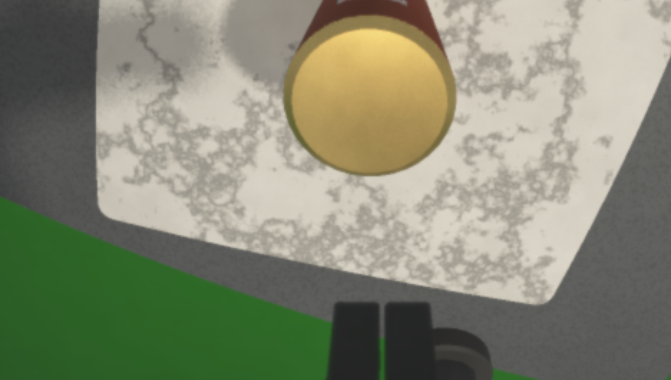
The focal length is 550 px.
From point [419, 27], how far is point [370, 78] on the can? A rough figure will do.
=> That's roughly 1 inch.
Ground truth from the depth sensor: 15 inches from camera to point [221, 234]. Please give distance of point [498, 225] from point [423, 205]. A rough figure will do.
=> 2 inches
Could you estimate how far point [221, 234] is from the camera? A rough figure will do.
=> It's 15 inches.
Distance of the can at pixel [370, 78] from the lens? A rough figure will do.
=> 7 inches.
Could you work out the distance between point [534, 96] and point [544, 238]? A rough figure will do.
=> Straight line: 4 inches.
